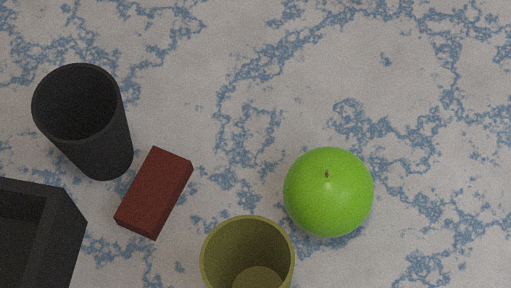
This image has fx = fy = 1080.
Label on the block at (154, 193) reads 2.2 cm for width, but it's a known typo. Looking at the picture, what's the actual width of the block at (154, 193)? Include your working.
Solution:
Distance ≈ 86.5 cm
Edge pixels: (133, 181), (175, 204)
Span in pixels = √((175 − 133)² + (204 − 181)²) = 48 px
Physical span = distance × span in pixels / focal length = 86.5 × 48 / 1080 = 3.8 cm
